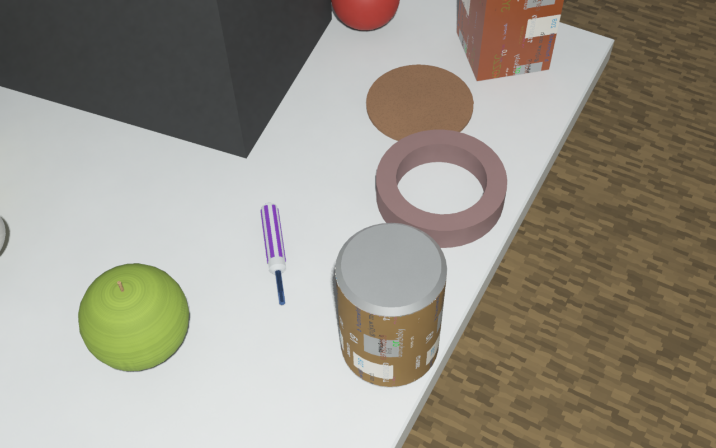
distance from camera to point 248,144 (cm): 76.4
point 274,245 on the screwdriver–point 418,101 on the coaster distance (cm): 20.9
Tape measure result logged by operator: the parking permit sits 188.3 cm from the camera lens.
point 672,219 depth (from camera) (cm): 184.2
